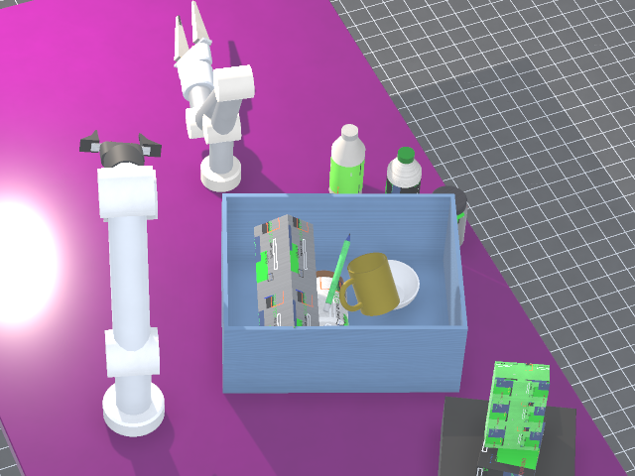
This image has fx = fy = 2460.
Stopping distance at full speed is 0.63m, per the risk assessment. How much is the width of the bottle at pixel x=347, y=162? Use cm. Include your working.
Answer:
Depth ≈ 437.8 cm
Edge pixels: (332, 158), (364, 160)
Span in the image = √((364 − 332)² + (160 − 158)²) = 32 px
Actual span = depth × span in the image ÷ focal length = 437.8 × 32 ÷ 2460 = 5.7 cm
